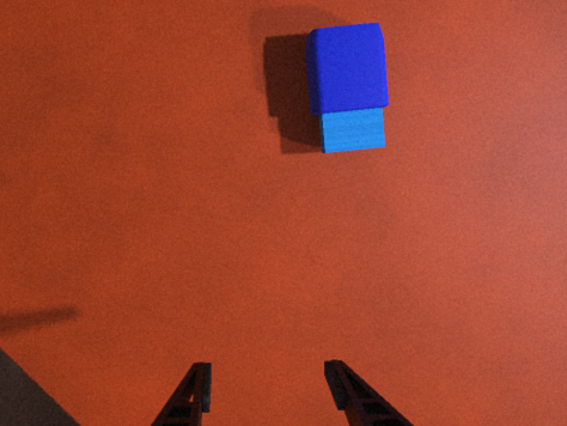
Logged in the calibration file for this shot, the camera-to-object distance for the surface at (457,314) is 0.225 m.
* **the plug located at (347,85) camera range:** 0.188 m
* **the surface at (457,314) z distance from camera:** 0.225 m
